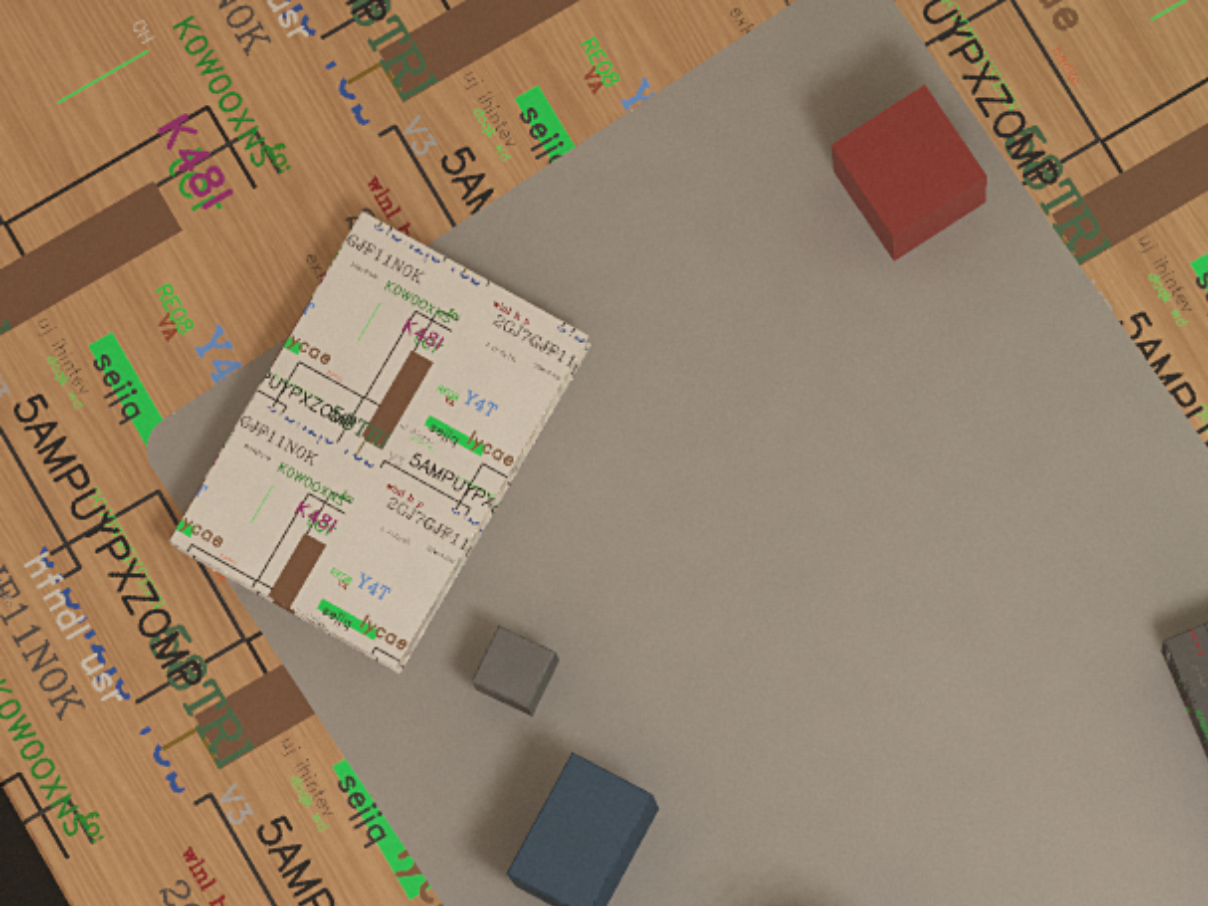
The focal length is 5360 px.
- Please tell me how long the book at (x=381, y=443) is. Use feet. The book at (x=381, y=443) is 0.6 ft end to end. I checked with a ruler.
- 0.6 ft
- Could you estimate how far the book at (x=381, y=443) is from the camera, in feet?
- approx. 8.3 ft
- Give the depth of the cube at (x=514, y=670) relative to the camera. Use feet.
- approx. 8.2 ft
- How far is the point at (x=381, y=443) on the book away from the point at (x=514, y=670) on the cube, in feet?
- approx. 0.4 ft
